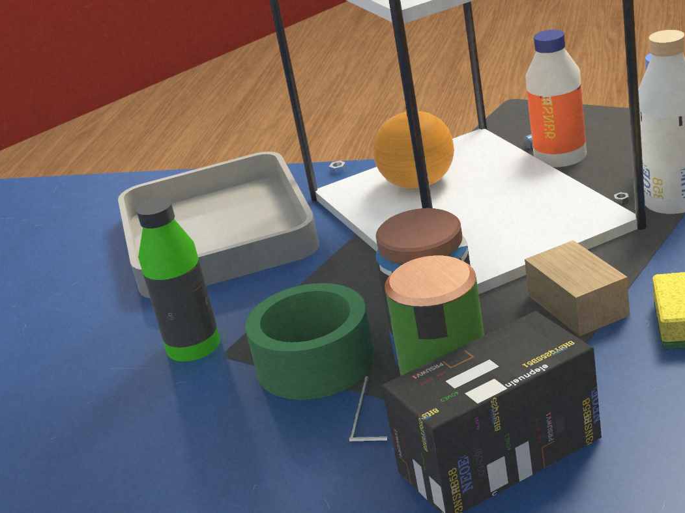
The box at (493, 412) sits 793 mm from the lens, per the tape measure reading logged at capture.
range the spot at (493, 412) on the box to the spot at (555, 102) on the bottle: 494 mm
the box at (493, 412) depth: 793 mm
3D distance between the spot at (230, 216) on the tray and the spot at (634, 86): 452 mm
